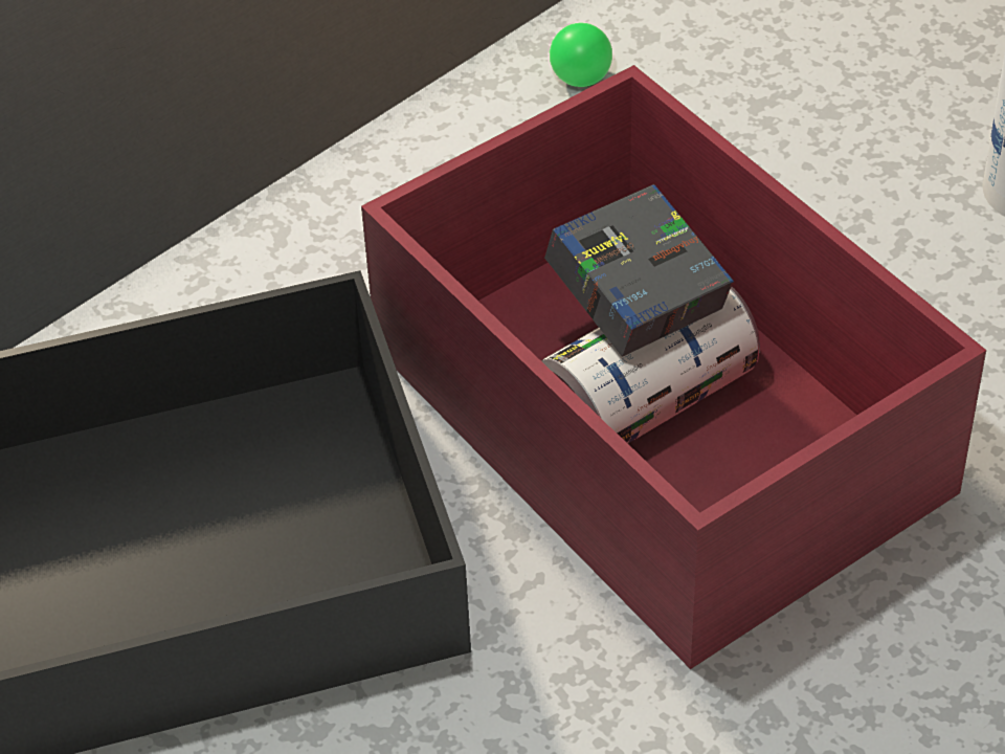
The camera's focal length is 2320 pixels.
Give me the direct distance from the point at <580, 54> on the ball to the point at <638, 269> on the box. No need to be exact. 28 centimetres
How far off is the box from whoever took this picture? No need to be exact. 131 centimetres
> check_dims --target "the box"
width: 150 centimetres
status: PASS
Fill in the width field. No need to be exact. 150 centimetres can't be right. It looks like about 8 centimetres.
